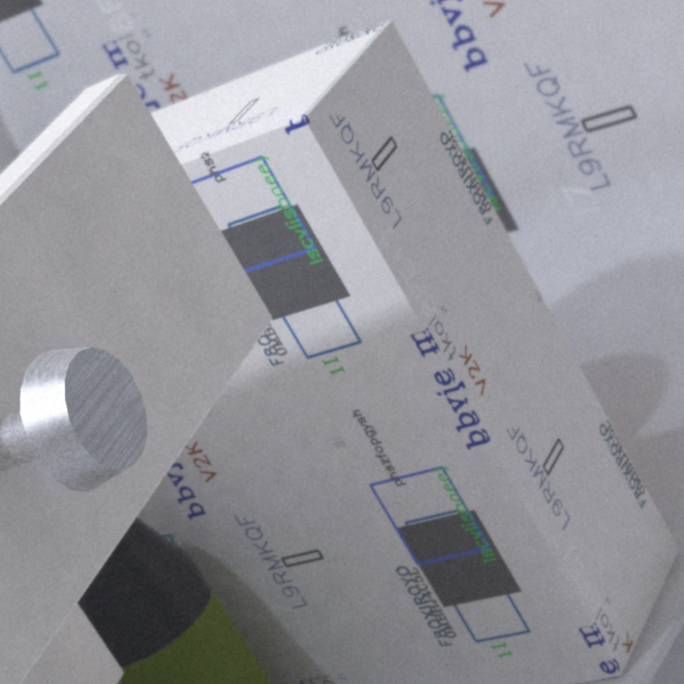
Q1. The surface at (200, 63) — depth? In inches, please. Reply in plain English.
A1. It's 45.2 inches away.

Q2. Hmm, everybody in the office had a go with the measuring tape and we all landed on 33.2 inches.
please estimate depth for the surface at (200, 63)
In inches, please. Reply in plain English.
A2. Depth: 33.2 inches.

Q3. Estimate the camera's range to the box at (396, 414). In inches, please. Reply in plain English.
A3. Depth: 18.5 inches.

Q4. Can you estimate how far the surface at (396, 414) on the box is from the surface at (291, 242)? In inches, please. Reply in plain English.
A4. It comes to 1.8 inches.

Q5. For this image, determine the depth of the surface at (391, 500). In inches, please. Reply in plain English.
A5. 19 inches.

